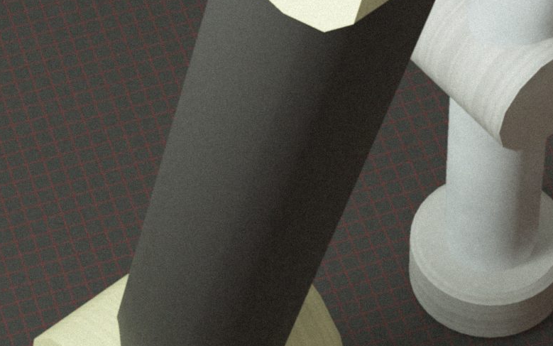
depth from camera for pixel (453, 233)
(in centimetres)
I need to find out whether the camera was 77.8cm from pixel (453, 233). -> 139.7cm
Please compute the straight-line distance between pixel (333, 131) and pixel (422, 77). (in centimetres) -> 53.3cm
